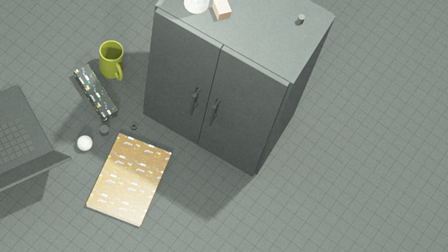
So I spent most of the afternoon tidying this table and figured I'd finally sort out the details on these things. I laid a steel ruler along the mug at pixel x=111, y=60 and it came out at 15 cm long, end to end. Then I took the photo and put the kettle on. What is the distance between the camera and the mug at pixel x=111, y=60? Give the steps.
True size = 15.0 cm (from the question)
Endpoints: (111, 40), (111, 78)
Size in pixels = 78 - 40 = 38 px
Focal length: about 990 px
Depth = focal length * true size / size in pixels = 990 * 15.0 / 38 = 390.8 cm
